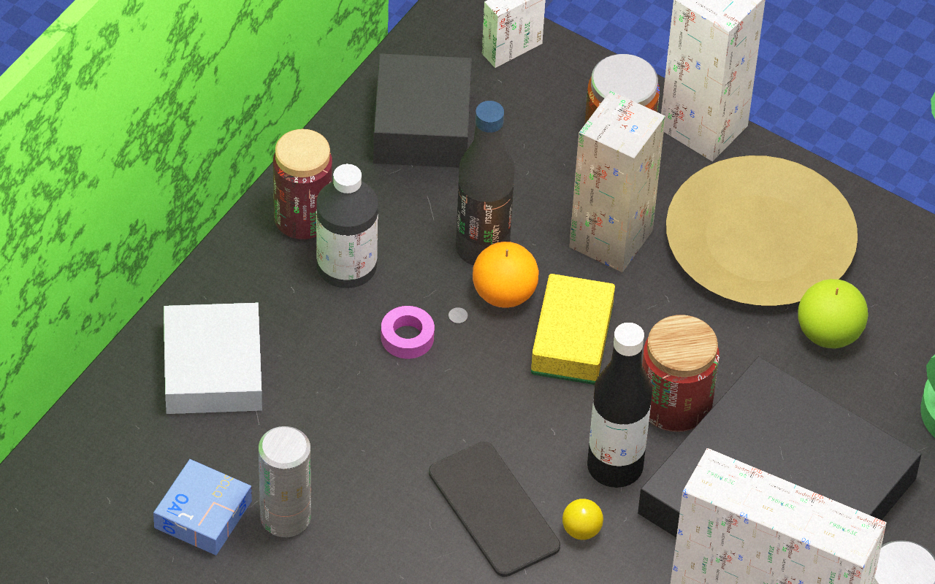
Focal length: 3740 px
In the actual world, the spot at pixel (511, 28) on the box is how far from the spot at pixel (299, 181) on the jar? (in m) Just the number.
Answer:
0.36
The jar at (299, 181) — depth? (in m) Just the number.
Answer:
4.07
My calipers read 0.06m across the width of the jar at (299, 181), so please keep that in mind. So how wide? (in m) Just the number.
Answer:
0.06
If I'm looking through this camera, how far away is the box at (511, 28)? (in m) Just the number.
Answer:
4.37
